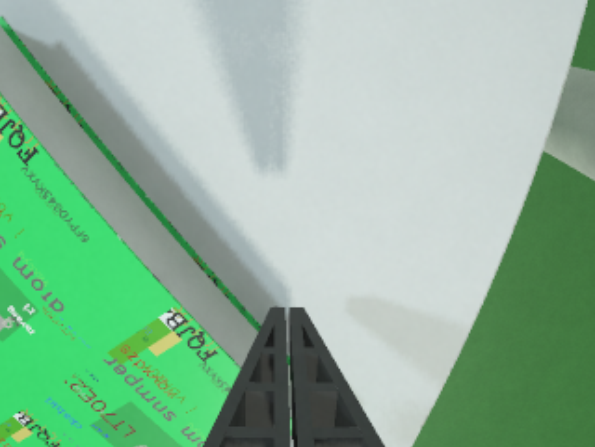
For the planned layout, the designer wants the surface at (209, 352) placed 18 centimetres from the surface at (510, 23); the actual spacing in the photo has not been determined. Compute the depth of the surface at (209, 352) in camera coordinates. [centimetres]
14.1 cm
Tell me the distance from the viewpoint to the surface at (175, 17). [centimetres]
13.8 cm
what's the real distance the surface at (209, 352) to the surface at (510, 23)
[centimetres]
13 cm
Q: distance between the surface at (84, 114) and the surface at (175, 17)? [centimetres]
4 cm
